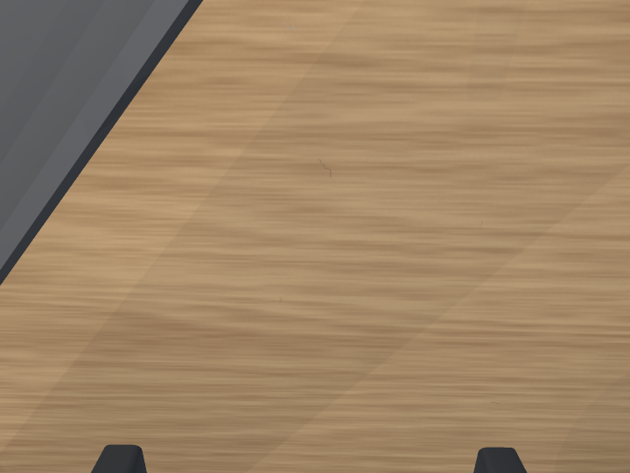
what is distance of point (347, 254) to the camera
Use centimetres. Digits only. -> 15.1
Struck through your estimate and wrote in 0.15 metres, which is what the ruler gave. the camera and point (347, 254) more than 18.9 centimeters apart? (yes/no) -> No
